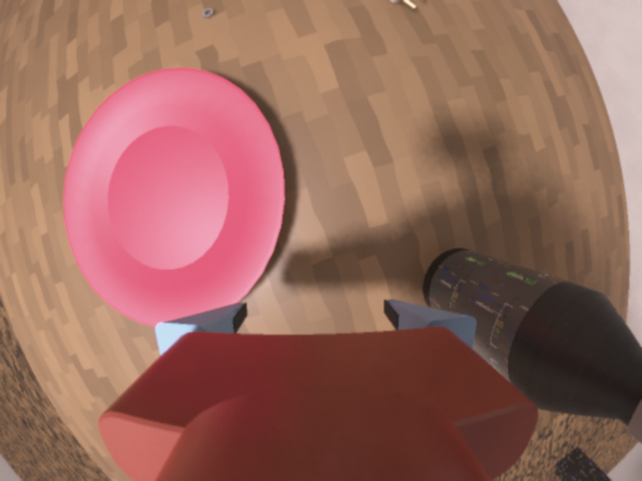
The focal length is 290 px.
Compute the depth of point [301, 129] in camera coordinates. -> Its depth is about 8.3 inches.
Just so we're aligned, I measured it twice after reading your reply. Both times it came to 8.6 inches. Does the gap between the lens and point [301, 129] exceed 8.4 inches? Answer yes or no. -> yes
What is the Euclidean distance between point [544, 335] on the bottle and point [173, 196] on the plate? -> 10.5 inches
